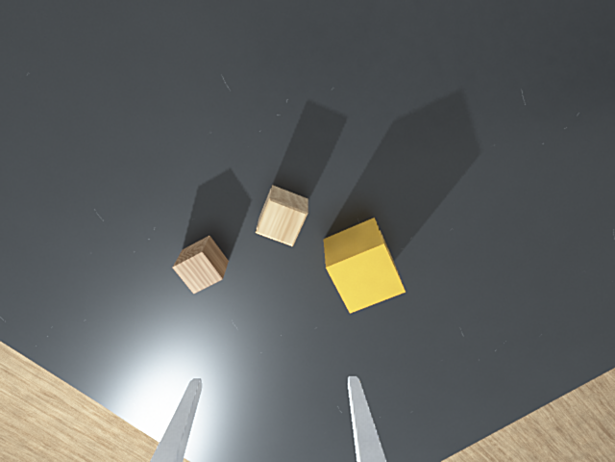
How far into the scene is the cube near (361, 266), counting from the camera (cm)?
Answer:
31.6cm.
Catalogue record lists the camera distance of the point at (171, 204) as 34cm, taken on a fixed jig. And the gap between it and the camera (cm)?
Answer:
34cm.
